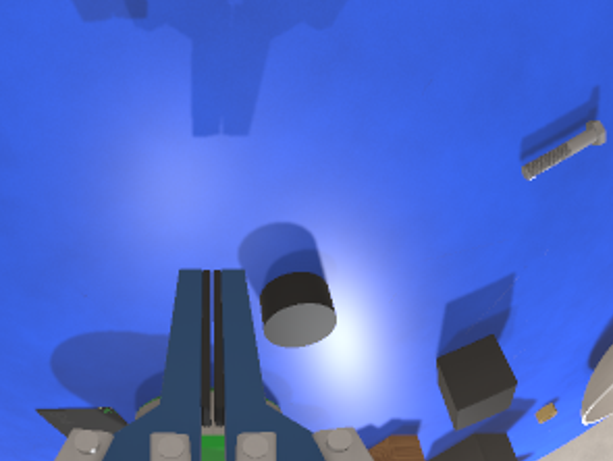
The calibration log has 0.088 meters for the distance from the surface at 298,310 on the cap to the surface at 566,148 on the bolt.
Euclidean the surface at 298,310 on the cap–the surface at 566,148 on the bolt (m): 0.088
